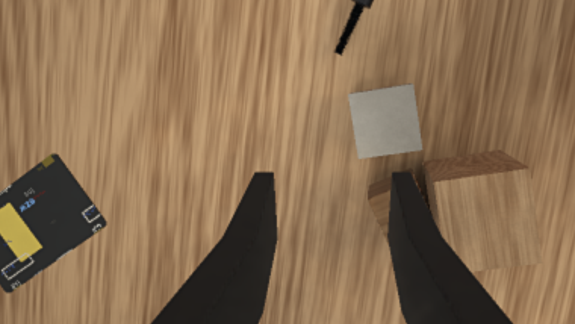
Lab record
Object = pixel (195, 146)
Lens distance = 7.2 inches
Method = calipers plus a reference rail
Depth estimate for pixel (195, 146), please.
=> 7.2 inches
